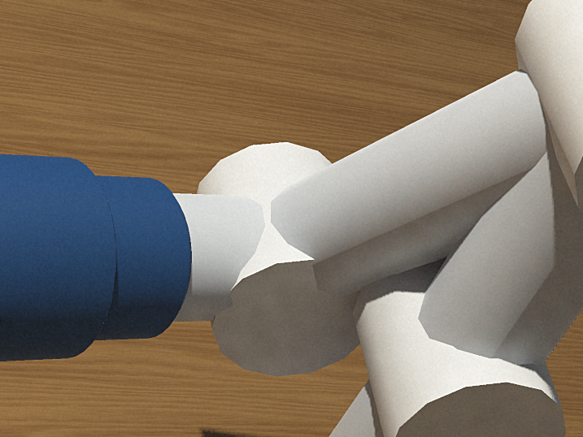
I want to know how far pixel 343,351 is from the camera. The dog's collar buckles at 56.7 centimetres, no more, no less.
67.7 centimetres

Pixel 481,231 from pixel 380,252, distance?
5.5 centimetres

